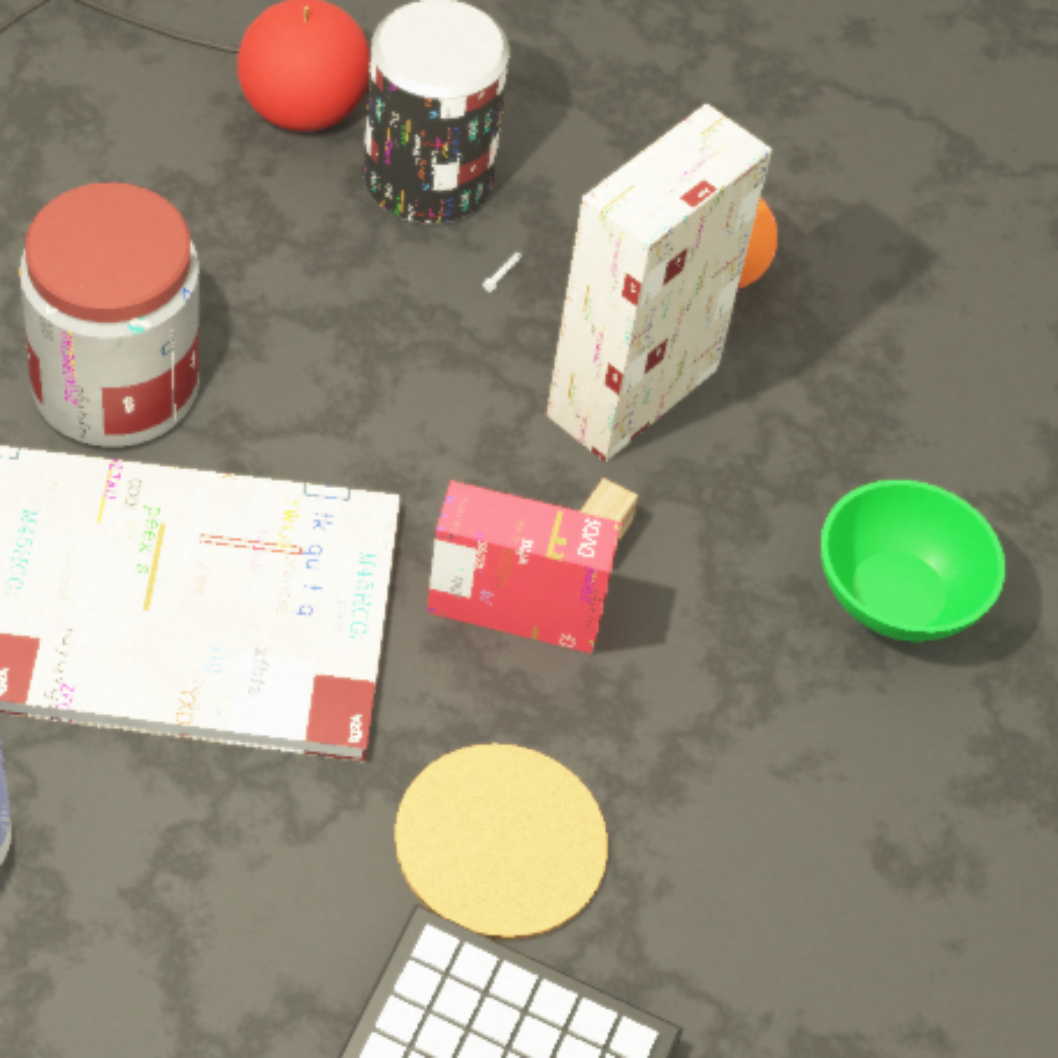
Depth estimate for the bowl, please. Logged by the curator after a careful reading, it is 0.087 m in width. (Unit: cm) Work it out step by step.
True size ≈ 8.7 cm (from the question)
Edges: (822, 560), (1003, 560)
Size in the image = 1003 − 822 = 181 px
Focal length ≈ 2550 px
Distance from the camera = focal length × true size / size in the image = 2550 × 8.7 / 181 = 122.6 cm
